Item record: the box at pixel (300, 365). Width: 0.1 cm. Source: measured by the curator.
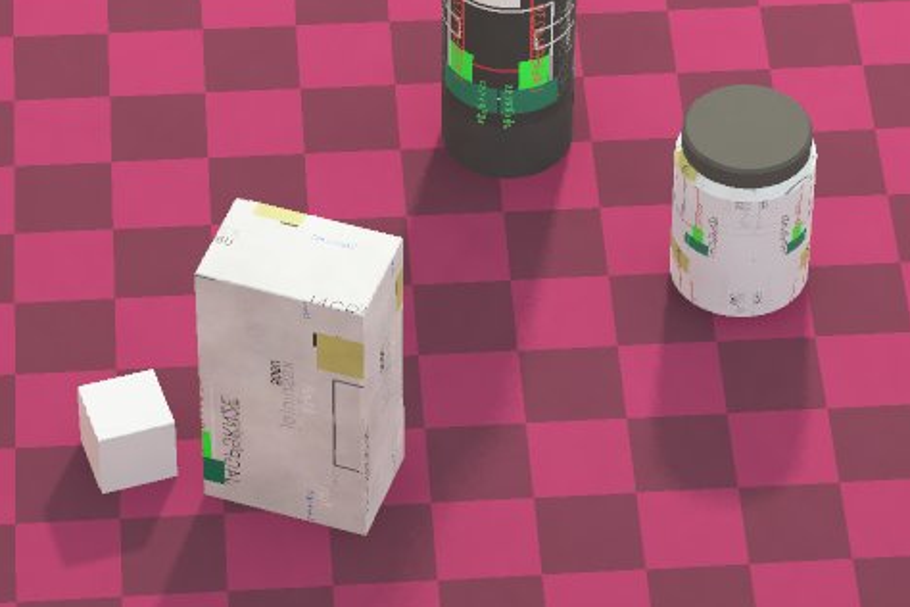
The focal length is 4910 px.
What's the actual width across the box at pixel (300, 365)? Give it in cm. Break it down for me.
0.1 cm can't be right, so I'll go by the picture.
Depth ≈ 256.3 cm
Opposite edges: (200, 366), (402, 366)
Apparent span = 402 - 200 = 202 px
Physical span = depth · apparent span / focal length = 256.3 · 202 / 4910 = 10.5 cm
